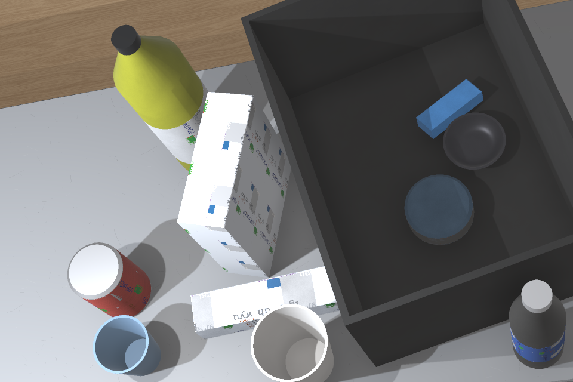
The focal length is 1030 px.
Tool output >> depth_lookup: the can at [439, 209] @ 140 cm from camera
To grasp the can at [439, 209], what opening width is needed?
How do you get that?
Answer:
Depth = 140.0 cm (from the question)
Edge pixels: (406, 219), (471, 200)
Apparent span = sqrt((471 - 406)^2 + (219 - 200)^2) = 68 px
Physical span = depth * apparent span / focal length = 140.0 * 68 / 1030 = 9.2 cm
